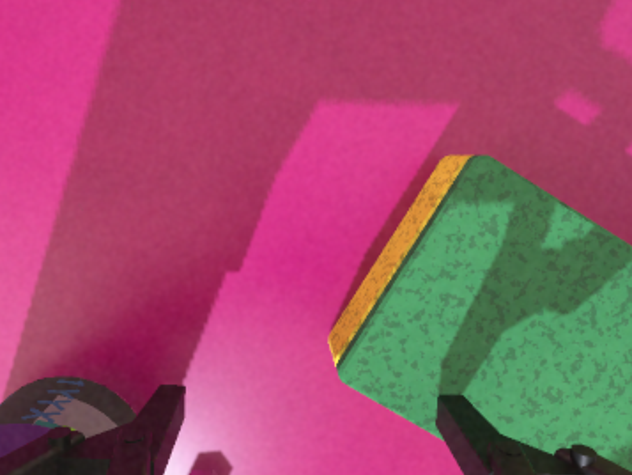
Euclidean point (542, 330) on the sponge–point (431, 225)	4.2 centimeters
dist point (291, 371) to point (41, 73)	12.2 centimeters
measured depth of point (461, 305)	13.5 centimeters
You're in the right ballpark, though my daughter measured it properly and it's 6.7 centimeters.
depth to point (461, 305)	6.7 centimeters
